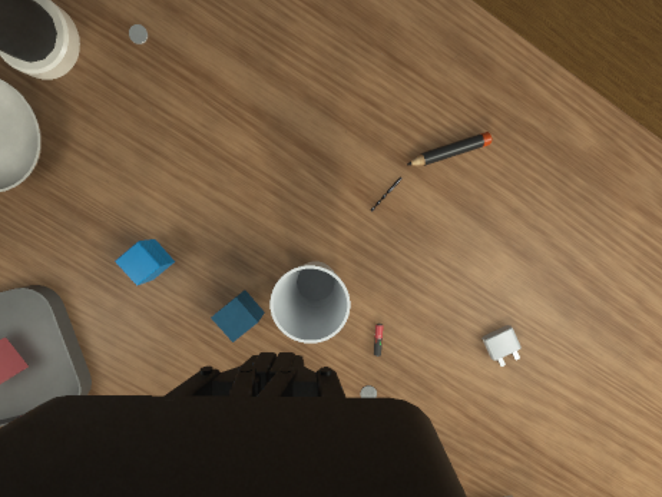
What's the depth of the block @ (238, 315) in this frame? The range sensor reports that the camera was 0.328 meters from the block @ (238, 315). 0.328 meters
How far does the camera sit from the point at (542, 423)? Approx. 0.376 meters
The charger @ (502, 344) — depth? Approx. 0.355 meters
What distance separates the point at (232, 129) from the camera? Approx. 0.343 meters
